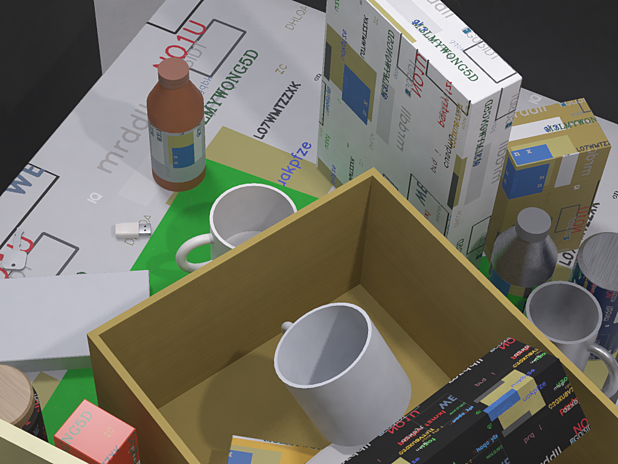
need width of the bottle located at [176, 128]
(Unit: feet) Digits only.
0.2
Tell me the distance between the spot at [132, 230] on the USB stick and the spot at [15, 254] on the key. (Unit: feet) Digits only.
0.4
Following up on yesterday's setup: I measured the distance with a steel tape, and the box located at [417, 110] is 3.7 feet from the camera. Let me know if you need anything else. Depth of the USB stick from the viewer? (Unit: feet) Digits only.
4.2
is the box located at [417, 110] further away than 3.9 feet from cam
No
